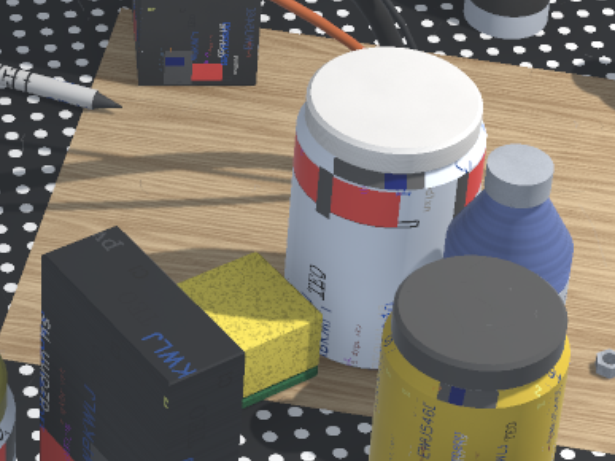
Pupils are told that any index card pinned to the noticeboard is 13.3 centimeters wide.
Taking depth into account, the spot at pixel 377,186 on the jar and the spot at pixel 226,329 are 10.1 centimeters apart.
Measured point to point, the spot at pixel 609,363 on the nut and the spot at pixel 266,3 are 33.8 centimeters apart.
